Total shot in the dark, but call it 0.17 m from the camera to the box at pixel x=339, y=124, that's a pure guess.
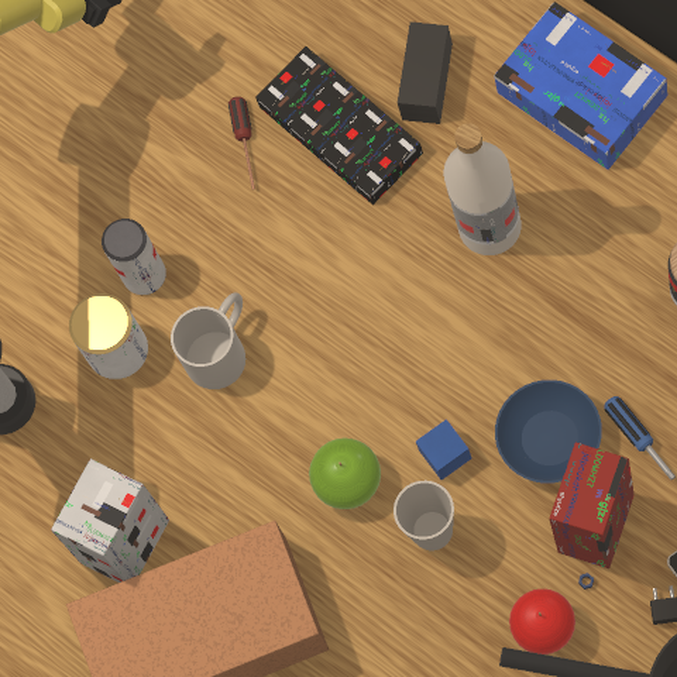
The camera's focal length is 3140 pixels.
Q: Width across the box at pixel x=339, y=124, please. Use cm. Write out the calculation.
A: Distance from the camera: about 378.5 cm
Opposite edges: (314, 153), (363, 96)
Size in pixels = sqrt((363 - 314)^2 + (153 - 96)^2) = 75 px
True size = distance from the camera * size in pixels / focal length = 378.5 * 75 / 3140 = 9.0 cm
